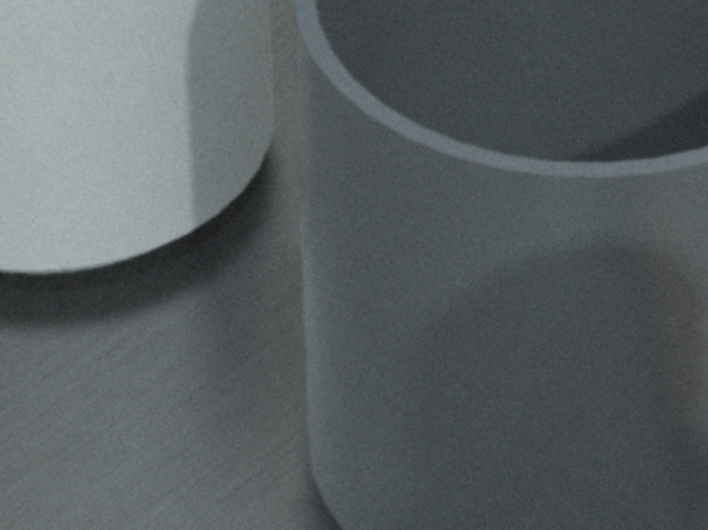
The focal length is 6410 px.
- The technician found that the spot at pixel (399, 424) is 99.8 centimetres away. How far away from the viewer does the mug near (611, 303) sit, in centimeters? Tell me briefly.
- That's 96.6 centimetres.
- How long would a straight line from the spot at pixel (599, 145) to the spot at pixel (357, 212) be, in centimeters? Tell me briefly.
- It comes to 9.2 centimetres.
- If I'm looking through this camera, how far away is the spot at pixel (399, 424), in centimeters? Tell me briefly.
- Based on your figure, 99.8 centimetres.
